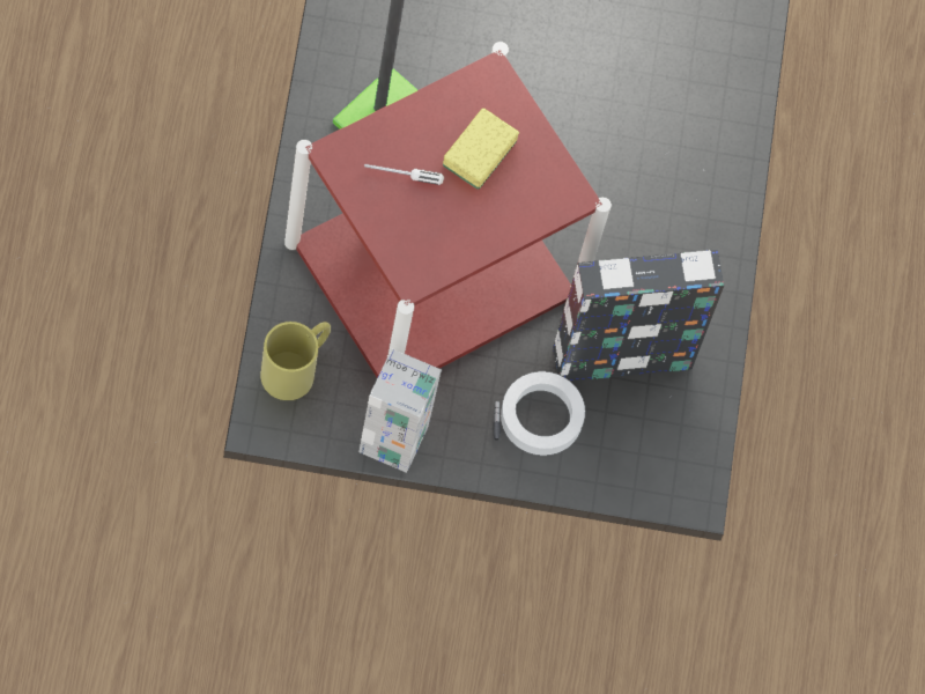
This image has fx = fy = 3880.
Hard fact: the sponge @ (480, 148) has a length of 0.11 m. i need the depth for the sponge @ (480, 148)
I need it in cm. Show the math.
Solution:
True span ≈ 11.0 cm (given)
Endpoints: (458, 176), (501, 122)
Apparent span = √((501 − 458)² + (176 − 122)²) = 69 px
Distance = focal length × true span ÷ apparent span = 3880 × 11.0 ÷ 69 = 618.6 cm
